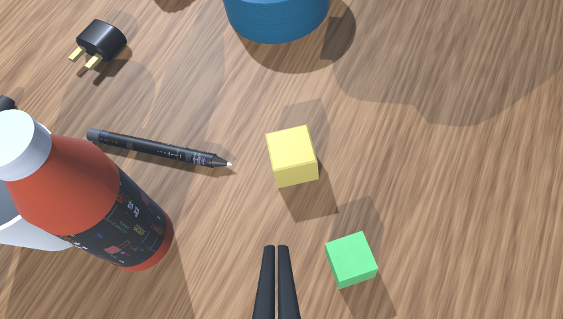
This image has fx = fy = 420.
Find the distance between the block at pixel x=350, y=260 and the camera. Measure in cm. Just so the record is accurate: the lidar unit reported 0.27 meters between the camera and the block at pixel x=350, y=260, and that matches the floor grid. 27
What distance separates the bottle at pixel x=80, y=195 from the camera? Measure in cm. 21.3
